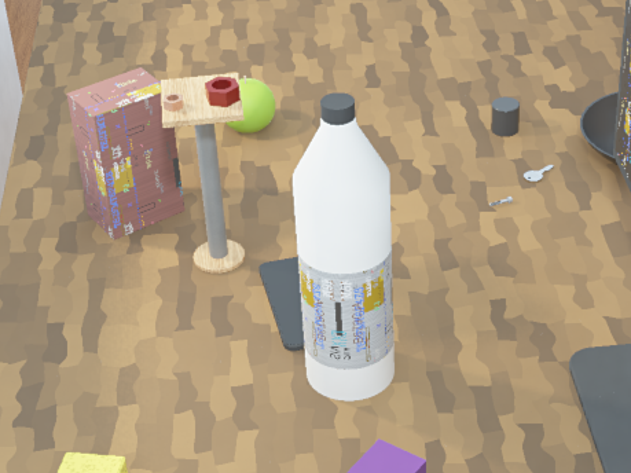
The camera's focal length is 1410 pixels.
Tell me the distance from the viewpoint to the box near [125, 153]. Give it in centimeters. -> The distance from the camera to the box near [125, 153] is 157 cm.
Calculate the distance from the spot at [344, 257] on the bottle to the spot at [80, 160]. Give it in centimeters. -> A string stretched from the spot at [344, 257] on the bottle to the spot at [80, 160] would measure 46 cm.
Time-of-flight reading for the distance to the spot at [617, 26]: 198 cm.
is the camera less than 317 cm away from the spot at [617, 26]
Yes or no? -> Yes
